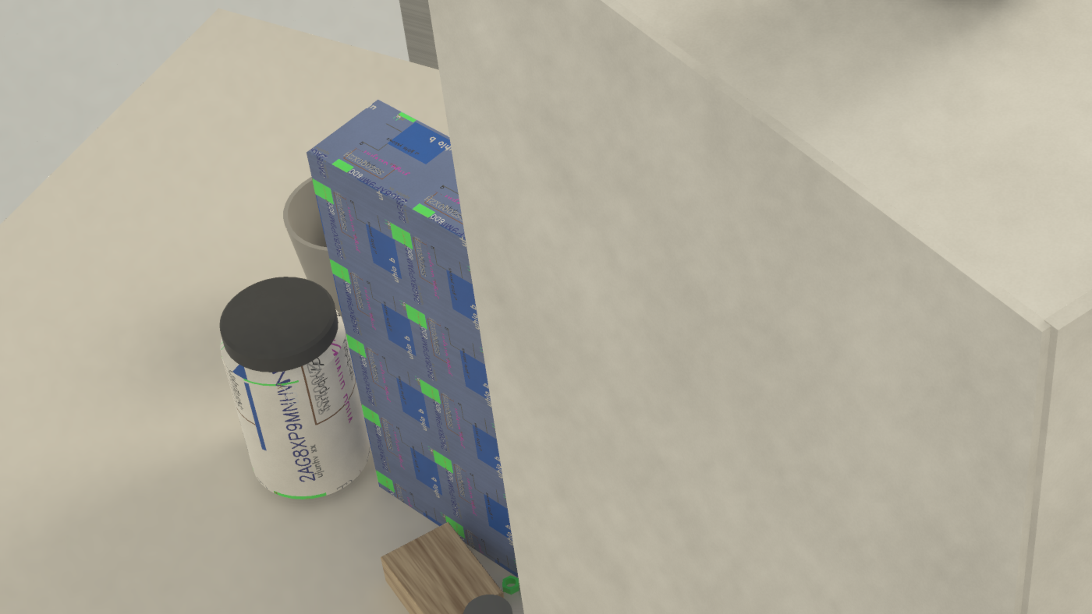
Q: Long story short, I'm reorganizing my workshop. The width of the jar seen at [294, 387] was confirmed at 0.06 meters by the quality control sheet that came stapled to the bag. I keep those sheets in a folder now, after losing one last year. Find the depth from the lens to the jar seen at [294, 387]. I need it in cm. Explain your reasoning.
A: Real span ≈ 6.0 cm (your figure)
Edges: (234, 401), (354, 374)
Apparent span = √((354 − 234)² + (401 − 374)²) = 123 px
Focal length ≈ 2180 px
Distance = focal length × real span ÷ apparent span = 2180 × 6.0 ÷ 123 = 106.3 cm
